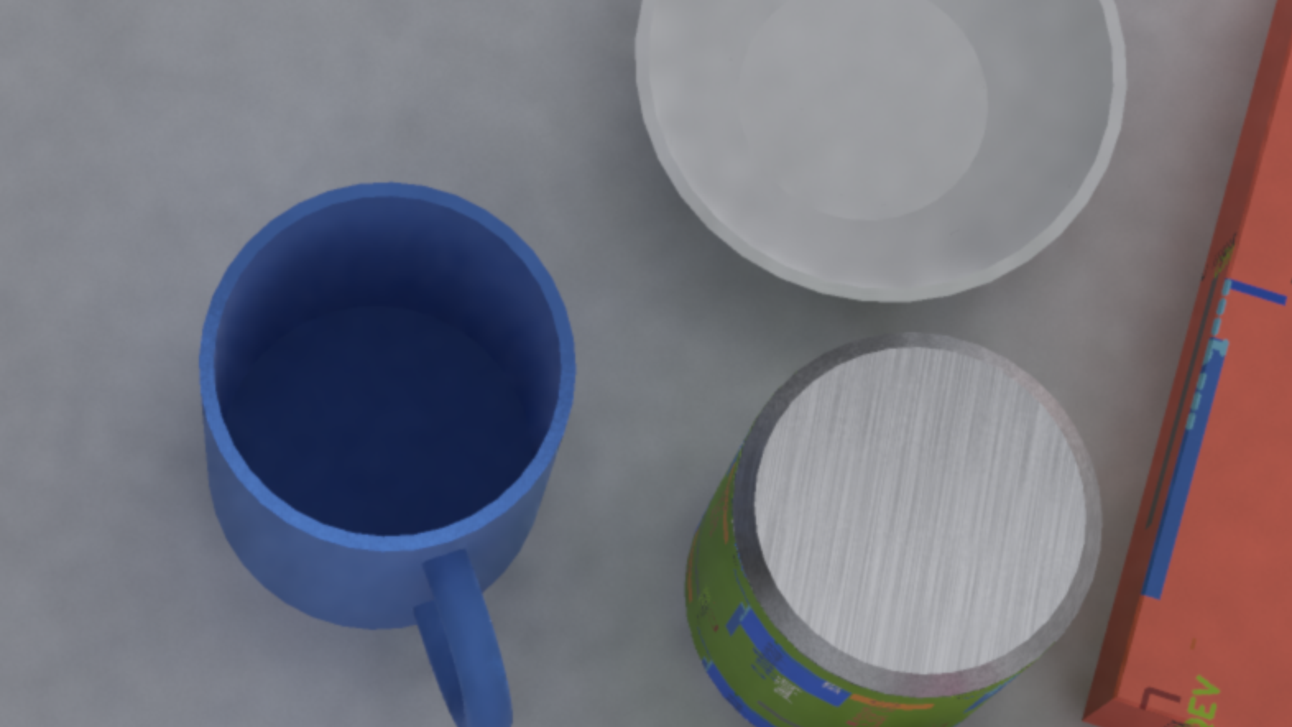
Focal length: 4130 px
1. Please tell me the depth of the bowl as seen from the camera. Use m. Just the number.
0.959
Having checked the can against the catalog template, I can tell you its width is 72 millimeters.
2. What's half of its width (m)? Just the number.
0.036
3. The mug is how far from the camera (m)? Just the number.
0.942
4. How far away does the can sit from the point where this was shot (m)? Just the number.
0.826
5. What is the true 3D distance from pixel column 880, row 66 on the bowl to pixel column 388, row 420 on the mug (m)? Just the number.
0.143
